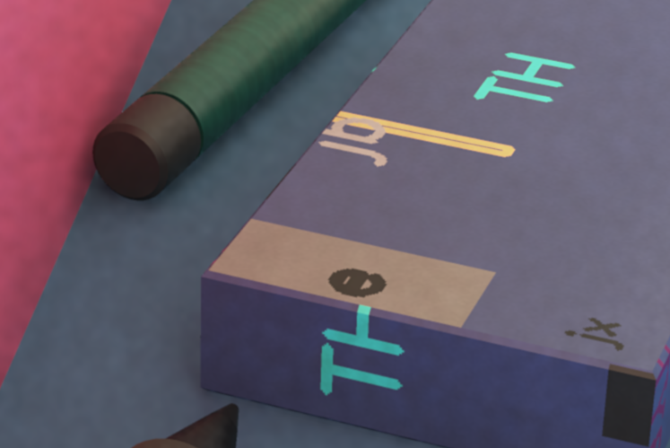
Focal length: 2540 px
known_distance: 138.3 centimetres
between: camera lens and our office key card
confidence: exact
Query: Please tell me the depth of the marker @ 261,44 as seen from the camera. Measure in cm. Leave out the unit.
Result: 44.3
